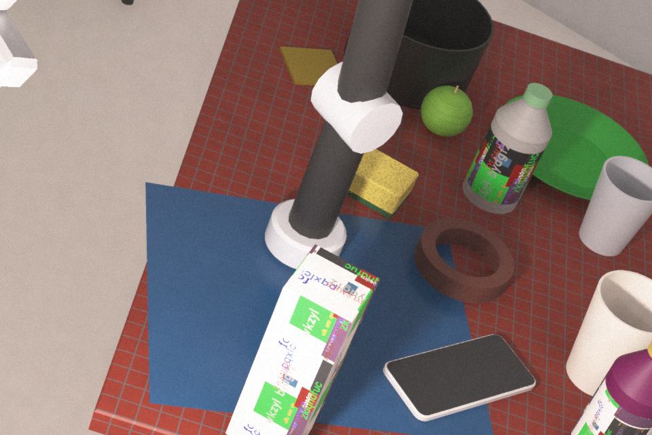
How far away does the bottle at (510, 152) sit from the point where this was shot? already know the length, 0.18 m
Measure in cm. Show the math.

Physical size = 18.0 cm, as given
Edges: (481, 208), (543, 86)
Apparent size = sqrt((543 - 481)**2 + (208 - 86)**2) = 137 px
Focal length ~ 1520 px
Distance from the camera = focal length * physical size / apparent size = 1520 * 18.0 / 137 = 199.7 cm
